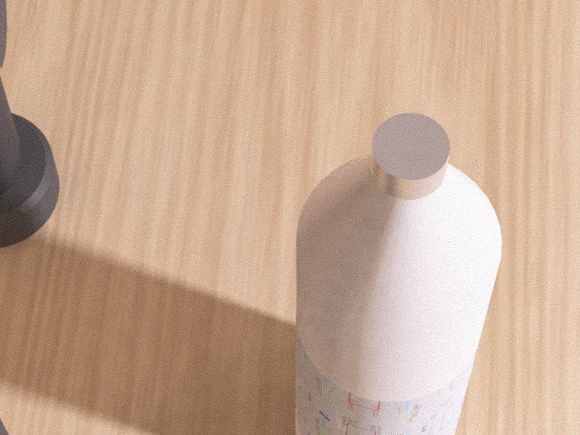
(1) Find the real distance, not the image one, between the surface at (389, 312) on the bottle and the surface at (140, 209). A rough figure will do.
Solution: Approx. 33 centimeters
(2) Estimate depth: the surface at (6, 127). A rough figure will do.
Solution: Approx. 87 centimeters
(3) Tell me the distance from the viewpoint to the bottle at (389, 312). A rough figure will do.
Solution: Approx. 65 centimeters
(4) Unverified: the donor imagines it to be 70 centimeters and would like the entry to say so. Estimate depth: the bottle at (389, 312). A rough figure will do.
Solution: Approx. 65 centimeters
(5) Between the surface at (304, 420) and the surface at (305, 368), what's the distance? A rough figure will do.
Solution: Approx. 7 centimeters
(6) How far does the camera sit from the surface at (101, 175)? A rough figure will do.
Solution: Approx. 96 centimeters
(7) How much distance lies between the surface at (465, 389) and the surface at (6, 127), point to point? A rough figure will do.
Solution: Approx. 29 centimeters
